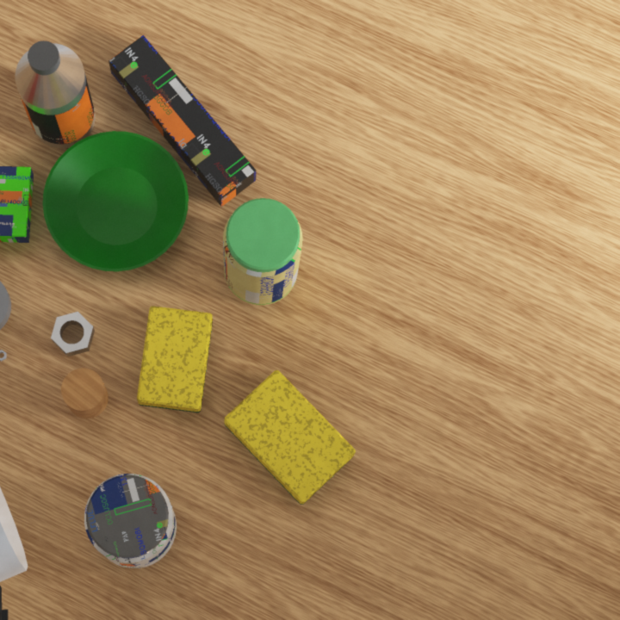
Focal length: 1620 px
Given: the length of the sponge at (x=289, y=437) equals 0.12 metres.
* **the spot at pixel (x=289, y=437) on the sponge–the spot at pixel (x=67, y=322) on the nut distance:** 0.26 metres
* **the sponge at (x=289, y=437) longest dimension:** 0.12 metres
